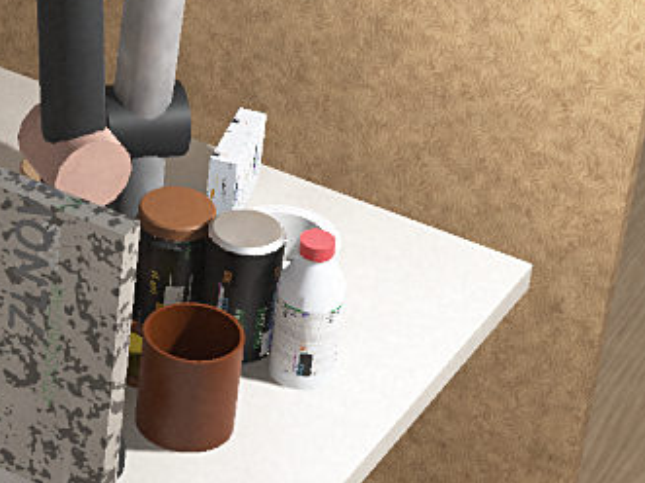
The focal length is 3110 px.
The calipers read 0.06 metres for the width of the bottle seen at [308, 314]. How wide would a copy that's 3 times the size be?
0.18 metres

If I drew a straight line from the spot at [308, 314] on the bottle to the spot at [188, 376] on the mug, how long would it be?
0.16 metres

